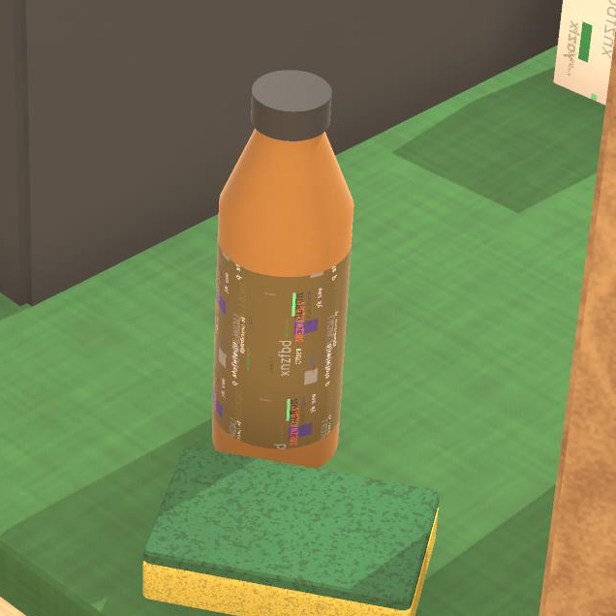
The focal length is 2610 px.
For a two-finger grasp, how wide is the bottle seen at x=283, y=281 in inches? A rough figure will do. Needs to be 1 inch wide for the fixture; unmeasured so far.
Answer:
About 2 inches
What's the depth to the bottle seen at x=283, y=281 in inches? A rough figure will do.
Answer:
About 39 inches
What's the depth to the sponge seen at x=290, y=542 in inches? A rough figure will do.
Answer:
About 39 inches
